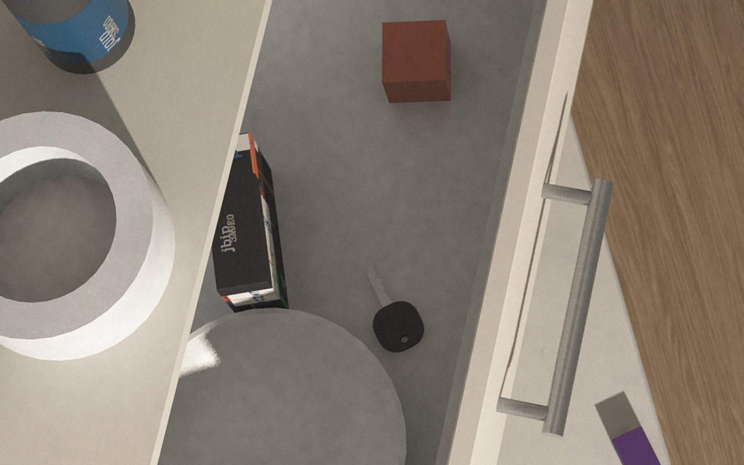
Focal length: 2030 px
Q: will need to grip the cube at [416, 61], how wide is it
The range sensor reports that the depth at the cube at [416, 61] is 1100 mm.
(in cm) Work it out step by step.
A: Depth ≈ 110.0 cm (your figure)
Opposite edges: (382, 62), (450, 60)
Size in pixels = √((450 − 382)² + (62 − 60)²) = 68 px
Real size = depth × size in pixels / focal length = 110.0 × 68 / 2030 = 3.7 cm
